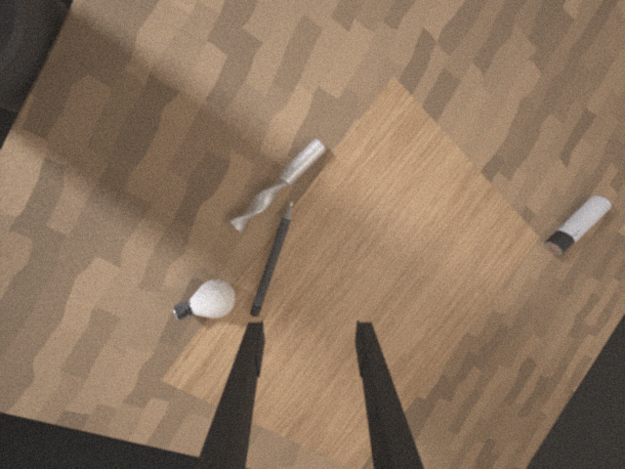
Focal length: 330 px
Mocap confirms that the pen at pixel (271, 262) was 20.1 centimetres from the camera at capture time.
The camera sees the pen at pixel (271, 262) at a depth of 20.1 centimetres.
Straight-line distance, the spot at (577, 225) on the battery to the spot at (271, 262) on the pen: 24 centimetres.
